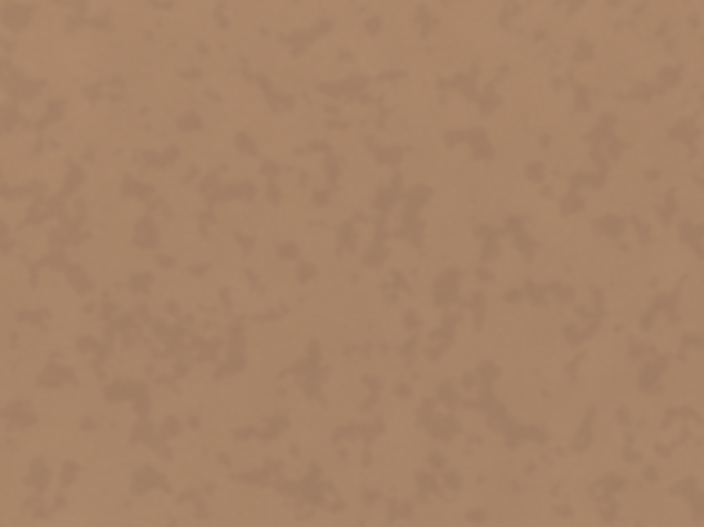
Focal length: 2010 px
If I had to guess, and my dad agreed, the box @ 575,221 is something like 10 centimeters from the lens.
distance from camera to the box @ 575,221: 13 centimeters
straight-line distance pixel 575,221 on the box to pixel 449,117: 1 centimeter
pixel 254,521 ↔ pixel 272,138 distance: 3 centimeters
